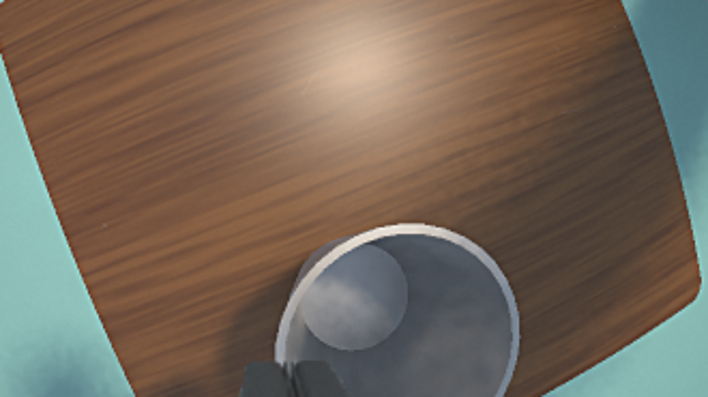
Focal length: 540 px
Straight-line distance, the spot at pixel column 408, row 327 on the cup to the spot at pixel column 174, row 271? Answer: 0.119 m
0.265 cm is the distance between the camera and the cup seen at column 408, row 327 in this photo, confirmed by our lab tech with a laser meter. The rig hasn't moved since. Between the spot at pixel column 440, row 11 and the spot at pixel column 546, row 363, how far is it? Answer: 0.204 m
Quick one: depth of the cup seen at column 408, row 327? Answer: That 0.265 cm doesn't fit this picture. I'd estimate 0.265 m.
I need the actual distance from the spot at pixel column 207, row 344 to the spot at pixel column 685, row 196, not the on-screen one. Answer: 0.305 m
